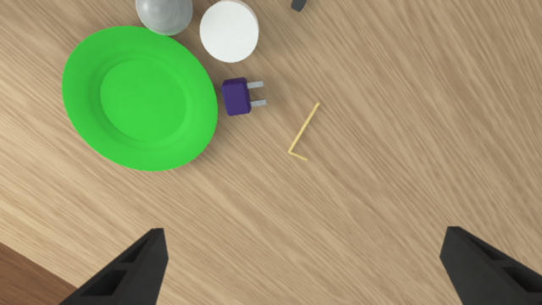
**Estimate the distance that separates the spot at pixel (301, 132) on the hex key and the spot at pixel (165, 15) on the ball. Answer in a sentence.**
The segment joining the spot at pixel (301, 132) on the hex key and the spot at pixel (165, 15) on the ball has a length of 201 mm.

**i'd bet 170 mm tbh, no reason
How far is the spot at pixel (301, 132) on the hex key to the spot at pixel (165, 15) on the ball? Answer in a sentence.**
The spot at pixel (301, 132) on the hex key and the spot at pixel (165, 15) on the ball are 201 mm apart.

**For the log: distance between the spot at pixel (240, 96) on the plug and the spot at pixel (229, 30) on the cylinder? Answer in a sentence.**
In the real scene, the spot at pixel (240, 96) on the plug and the spot at pixel (229, 30) on the cylinder are separated by 70 mm, point to point.

